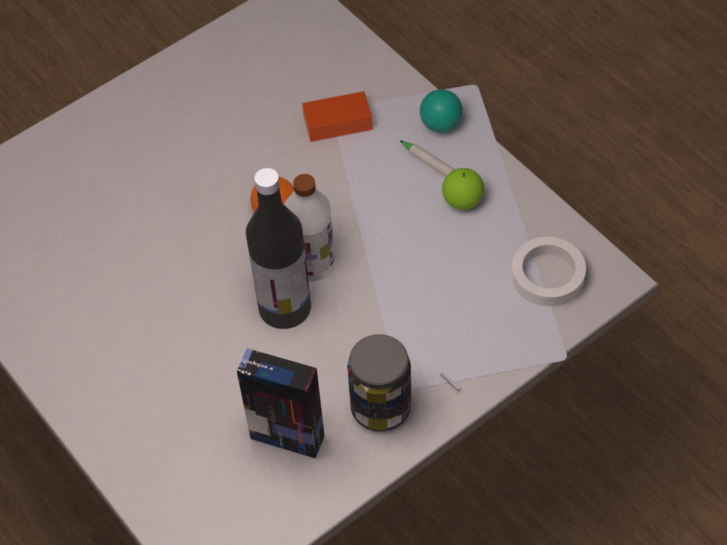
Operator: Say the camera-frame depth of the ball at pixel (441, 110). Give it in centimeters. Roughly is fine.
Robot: Approx. 221 centimetres
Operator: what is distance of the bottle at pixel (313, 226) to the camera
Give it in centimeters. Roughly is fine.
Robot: Approx. 200 centimetres
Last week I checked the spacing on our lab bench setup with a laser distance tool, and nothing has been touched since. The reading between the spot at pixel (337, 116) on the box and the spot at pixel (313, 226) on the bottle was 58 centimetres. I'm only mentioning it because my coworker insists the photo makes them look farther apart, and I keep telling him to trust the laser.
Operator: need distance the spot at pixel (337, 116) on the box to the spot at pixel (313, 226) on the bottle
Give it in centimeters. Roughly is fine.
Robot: 58 centimetres
